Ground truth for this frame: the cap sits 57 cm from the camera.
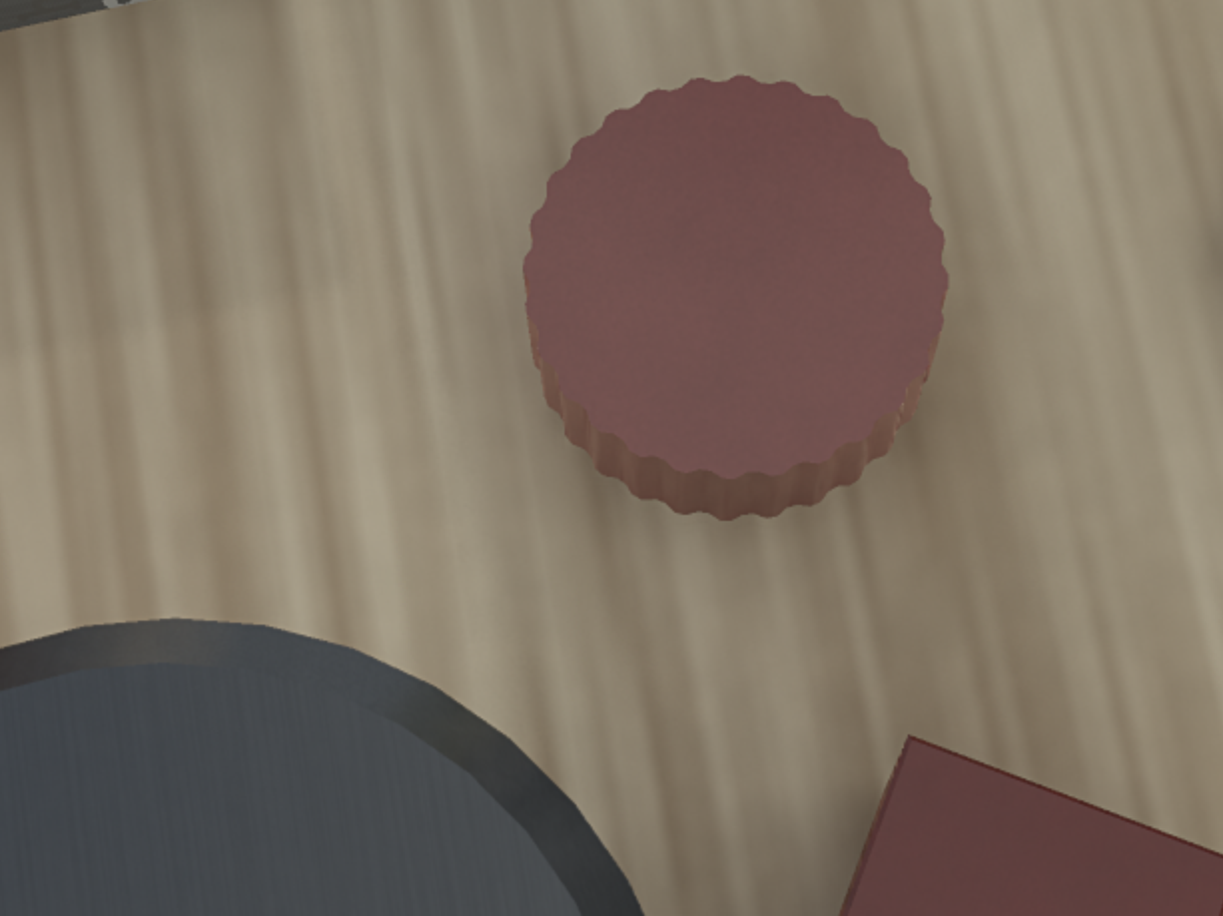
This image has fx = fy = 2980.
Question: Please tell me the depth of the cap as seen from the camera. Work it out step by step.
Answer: Distance ≈ 57.0 cm, as given
So the depth is 57.0 cm.
